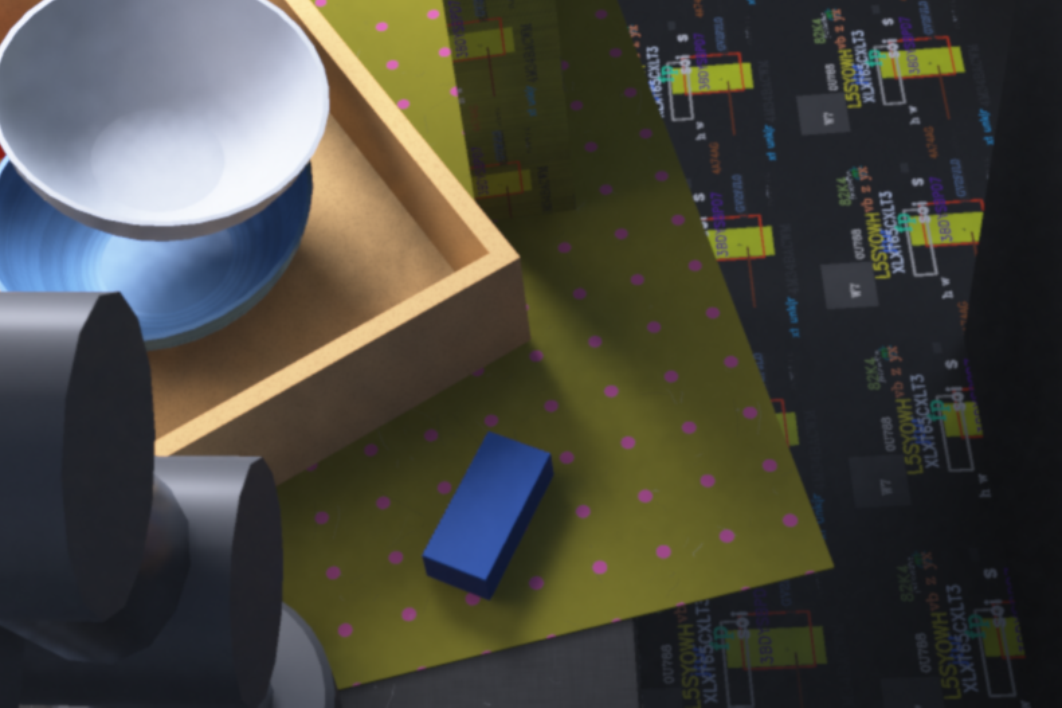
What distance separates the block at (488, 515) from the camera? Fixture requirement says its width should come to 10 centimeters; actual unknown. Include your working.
Physical size ≈ 3.8 cm
Opposite edges: (454, 497), (523, 532)
Apparent size = √((523 − 454)² + (532 − 497)²) = 77 px
Focal length ≈ 2070 px
Distance from the camera = focal length × physical size ÷ apparent size = 2070 × 3.8 ÷ 77 = 102.2 cm
